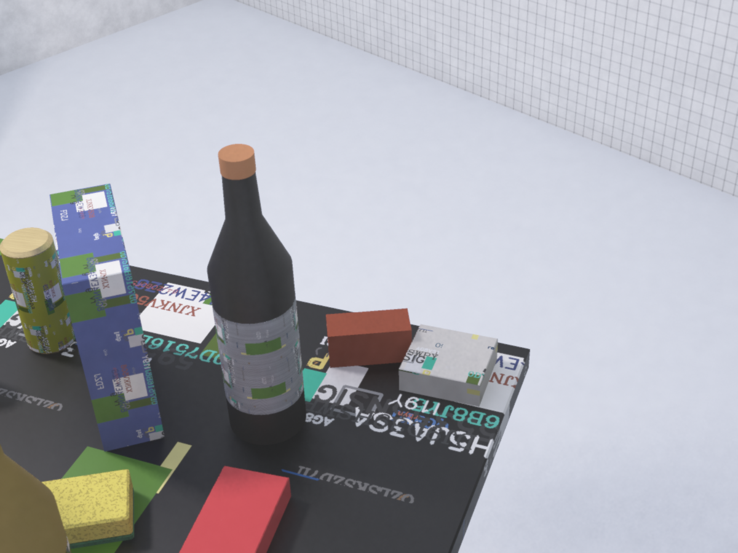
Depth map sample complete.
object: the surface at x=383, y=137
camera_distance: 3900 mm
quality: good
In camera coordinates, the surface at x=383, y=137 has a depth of 3900 mm.
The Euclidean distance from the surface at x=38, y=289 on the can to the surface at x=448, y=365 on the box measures 491 mm.
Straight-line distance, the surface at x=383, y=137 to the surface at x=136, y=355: 2856 mm.
